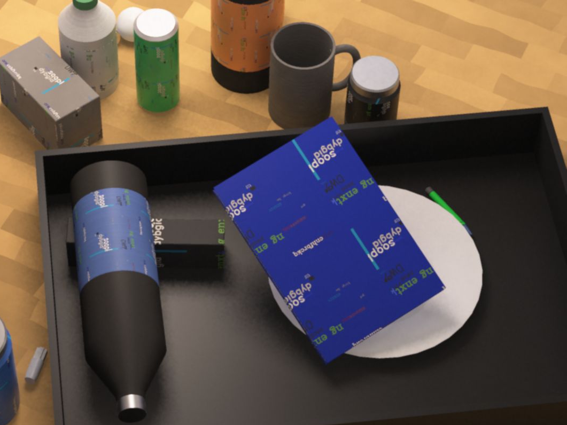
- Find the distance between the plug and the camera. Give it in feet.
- 6.5 feet.
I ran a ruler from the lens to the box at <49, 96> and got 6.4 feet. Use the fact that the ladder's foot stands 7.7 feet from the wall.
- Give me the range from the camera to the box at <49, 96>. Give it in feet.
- 6.4 feet.
